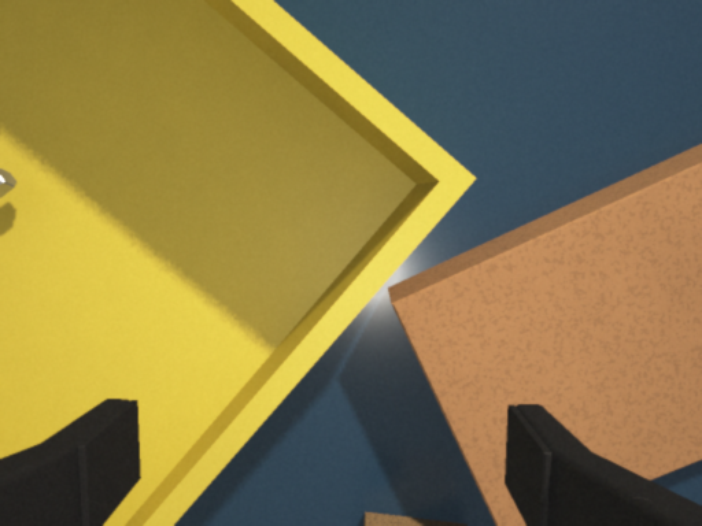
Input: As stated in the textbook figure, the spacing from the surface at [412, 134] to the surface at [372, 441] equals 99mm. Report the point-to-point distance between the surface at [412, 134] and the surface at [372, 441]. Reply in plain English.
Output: That's given as 99mm.
